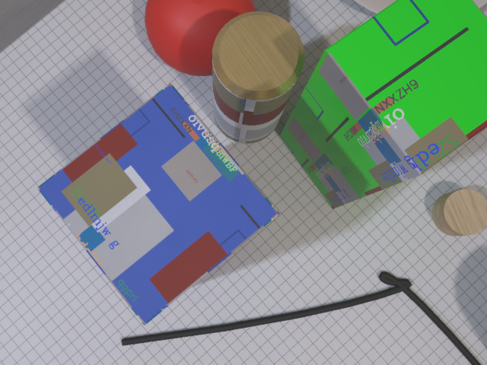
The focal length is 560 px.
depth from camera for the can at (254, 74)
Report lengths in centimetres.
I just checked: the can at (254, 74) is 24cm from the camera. 24
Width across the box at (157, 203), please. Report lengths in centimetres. 5.5
